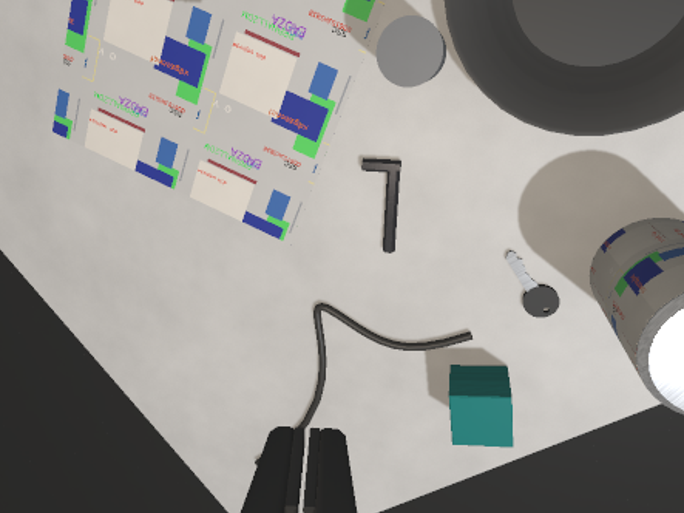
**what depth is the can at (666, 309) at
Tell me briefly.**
The can at (666, 309) sits about 9.5 inches away.

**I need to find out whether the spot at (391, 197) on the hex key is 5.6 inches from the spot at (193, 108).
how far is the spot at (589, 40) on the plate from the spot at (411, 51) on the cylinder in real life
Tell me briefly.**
Just about 4.3 inches.

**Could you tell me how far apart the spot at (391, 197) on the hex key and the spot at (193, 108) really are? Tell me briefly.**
Straight line: 6.1 inches.

